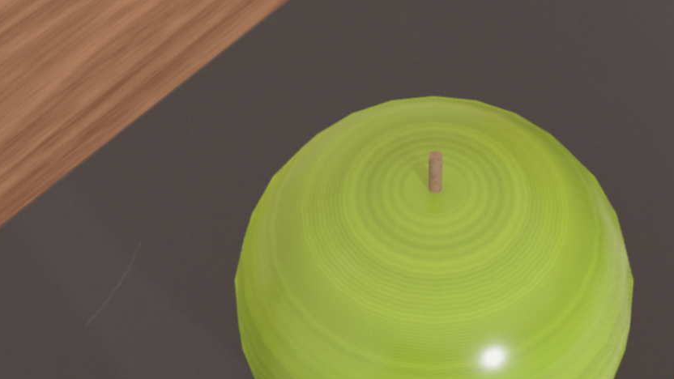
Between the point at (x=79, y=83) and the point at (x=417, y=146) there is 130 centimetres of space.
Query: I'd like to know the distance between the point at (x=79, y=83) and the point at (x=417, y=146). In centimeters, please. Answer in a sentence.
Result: Taking depth into account, the point at (x=79, y=83) and the point at (x=417, y=146) are 130 centimetres apart.
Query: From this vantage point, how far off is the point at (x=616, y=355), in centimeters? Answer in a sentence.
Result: Measured from the camera, the point at (x=616, y=355) is 33.7 centimetres away.
